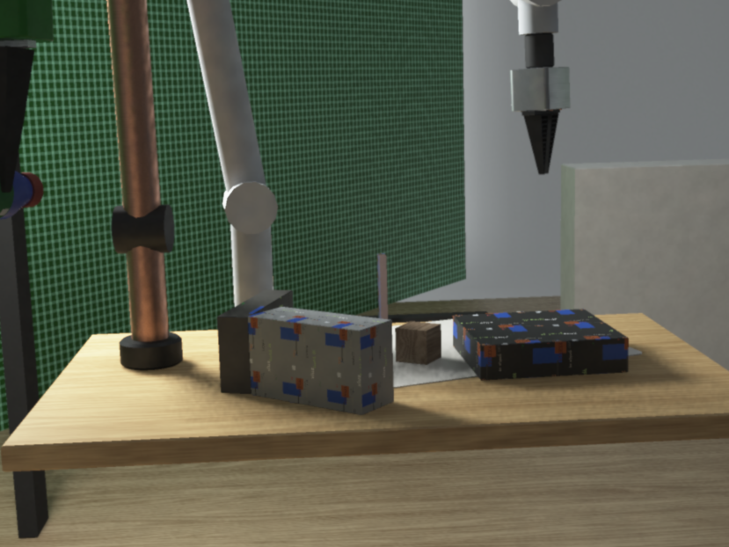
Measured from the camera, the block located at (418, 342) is 144 cm away.
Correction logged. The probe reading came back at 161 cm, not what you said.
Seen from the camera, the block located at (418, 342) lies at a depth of 161 cm.
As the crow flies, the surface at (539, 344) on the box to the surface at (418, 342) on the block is 18 cm.
